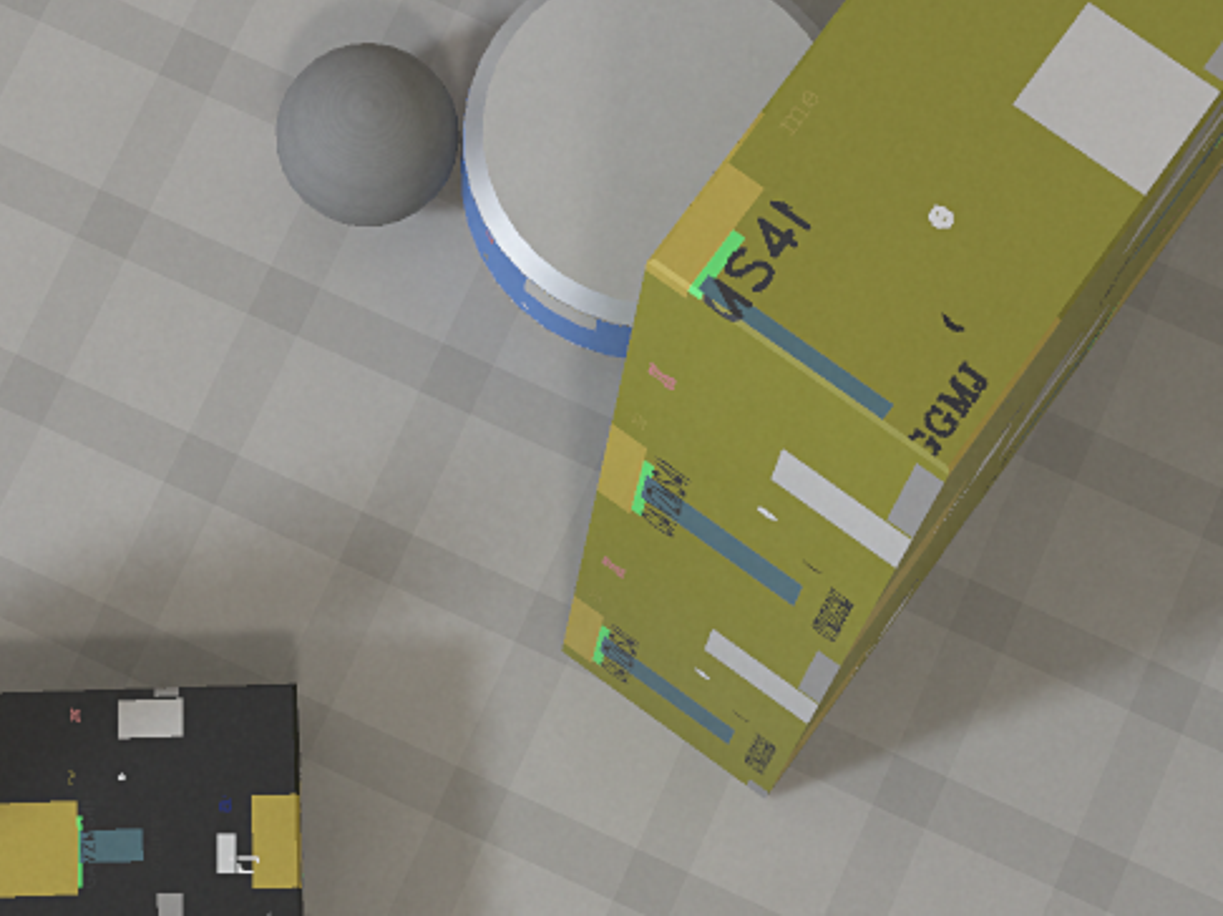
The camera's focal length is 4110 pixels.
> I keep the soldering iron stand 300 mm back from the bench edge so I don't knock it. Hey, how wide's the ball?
approximately 38 mm
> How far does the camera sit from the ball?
approximately 872 mm
